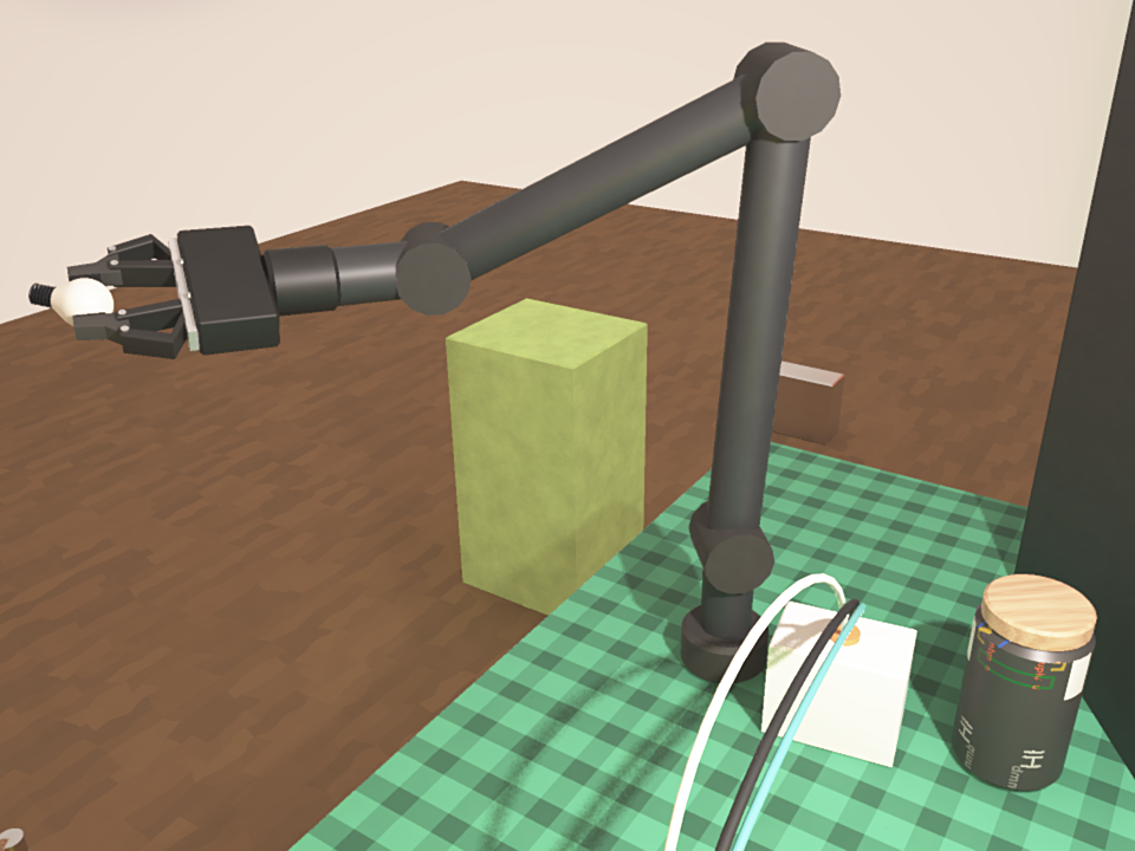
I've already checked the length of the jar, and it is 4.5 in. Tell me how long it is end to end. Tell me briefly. Along its longest axis, the jar measures 4.5 in.
